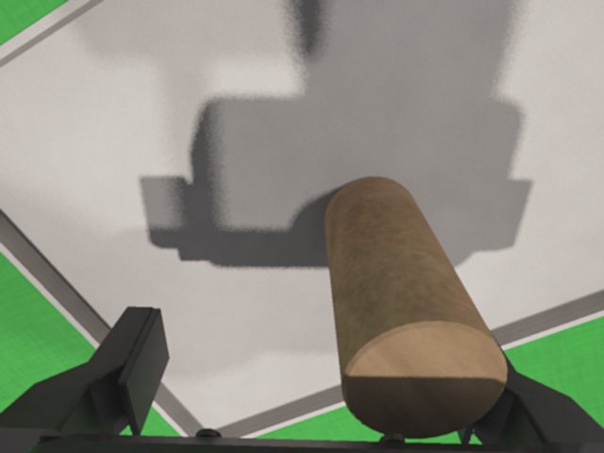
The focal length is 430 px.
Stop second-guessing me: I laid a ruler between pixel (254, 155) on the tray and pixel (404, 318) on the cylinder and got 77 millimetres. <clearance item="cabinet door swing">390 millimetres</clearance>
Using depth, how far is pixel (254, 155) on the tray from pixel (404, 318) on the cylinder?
77 millimetres
